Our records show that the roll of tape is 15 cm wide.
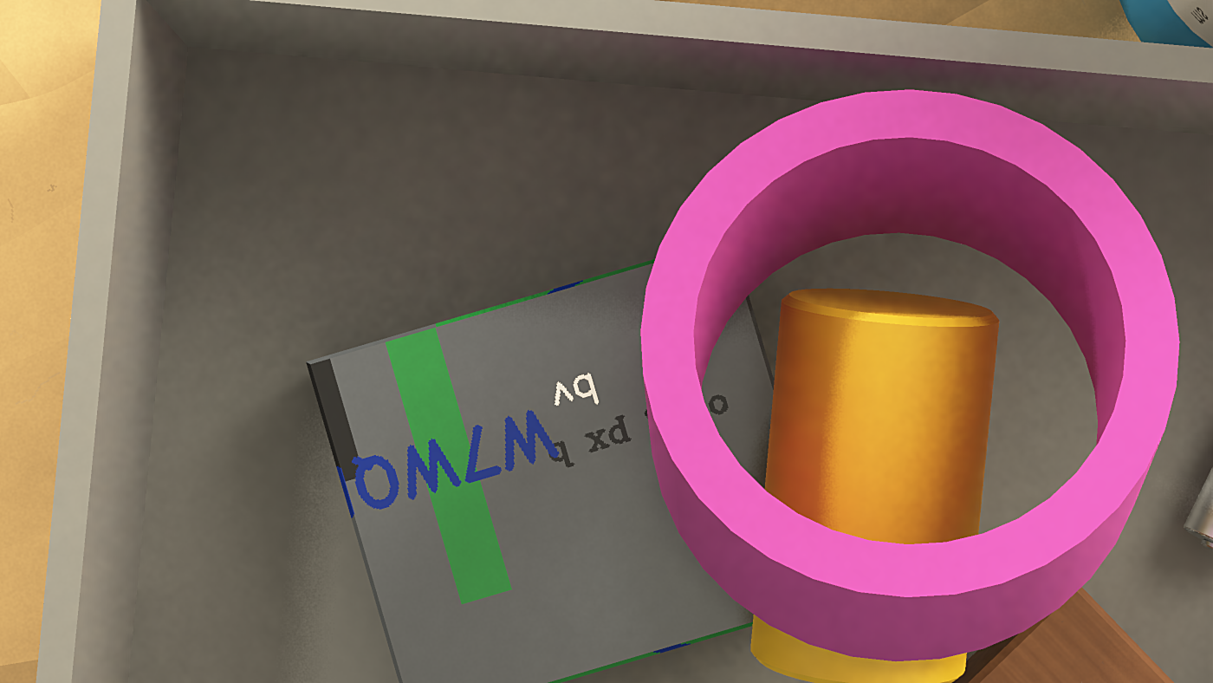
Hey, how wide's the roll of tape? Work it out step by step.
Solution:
True span = 15.0 cm (as stated)
So the width is 15.0 cm.
